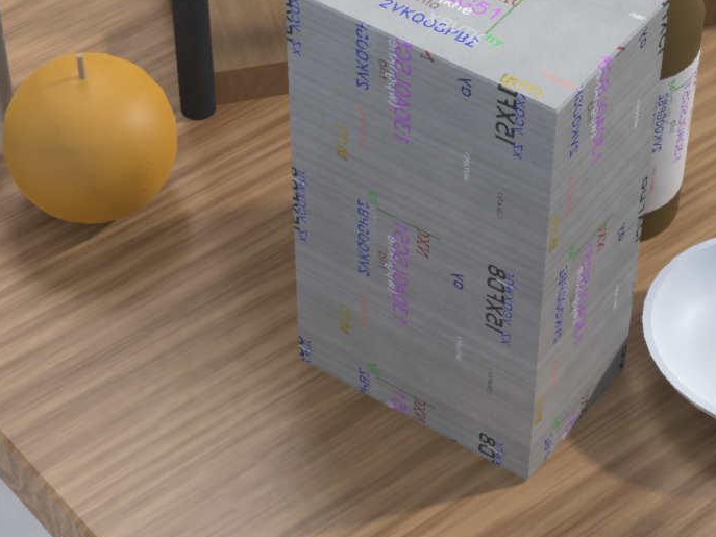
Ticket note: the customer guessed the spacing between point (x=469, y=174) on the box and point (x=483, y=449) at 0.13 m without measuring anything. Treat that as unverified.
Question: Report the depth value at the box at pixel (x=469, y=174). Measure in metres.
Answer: Around 0.649 m

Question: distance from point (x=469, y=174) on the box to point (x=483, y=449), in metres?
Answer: Around 0.122 m

